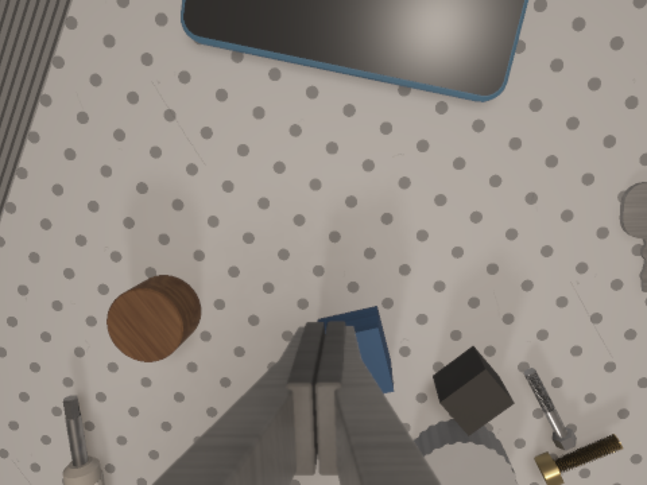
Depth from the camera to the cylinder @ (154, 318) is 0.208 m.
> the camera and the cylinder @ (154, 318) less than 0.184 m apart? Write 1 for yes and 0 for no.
0
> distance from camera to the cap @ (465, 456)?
0.211 m
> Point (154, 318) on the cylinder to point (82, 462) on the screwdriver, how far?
0.093 m
